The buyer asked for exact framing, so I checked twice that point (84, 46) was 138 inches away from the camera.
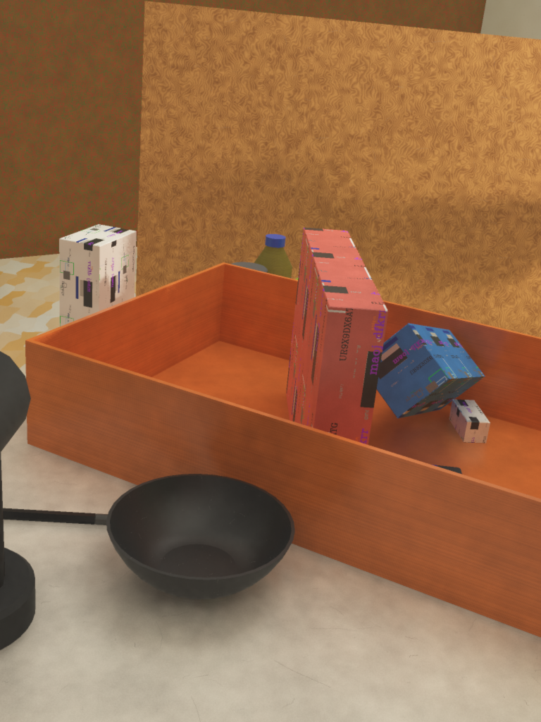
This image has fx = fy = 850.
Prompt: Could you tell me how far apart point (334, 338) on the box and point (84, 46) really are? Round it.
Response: 124 inches

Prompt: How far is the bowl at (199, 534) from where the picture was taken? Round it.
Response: 31 inches

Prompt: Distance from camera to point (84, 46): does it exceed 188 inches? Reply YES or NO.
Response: NO

